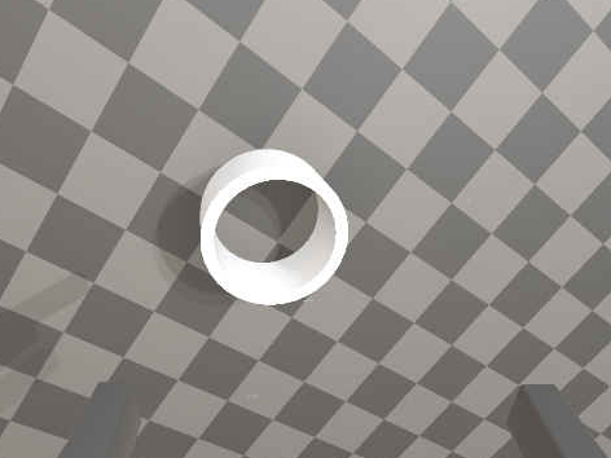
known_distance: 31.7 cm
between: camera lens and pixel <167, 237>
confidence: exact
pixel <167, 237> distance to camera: 31.7 cm
